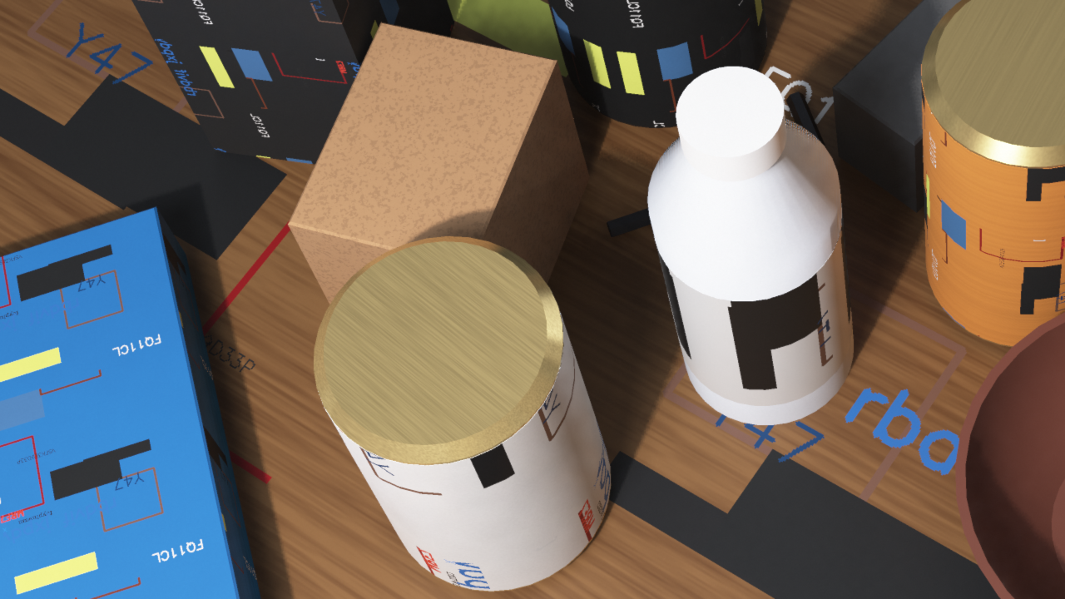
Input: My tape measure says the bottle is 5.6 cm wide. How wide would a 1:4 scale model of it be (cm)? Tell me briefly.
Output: Going by the figure you gave, it's 1.4 cm.
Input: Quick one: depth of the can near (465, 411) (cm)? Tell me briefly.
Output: In camera coordinates, the can near (465, 411) has a depth of 64.1 cm.
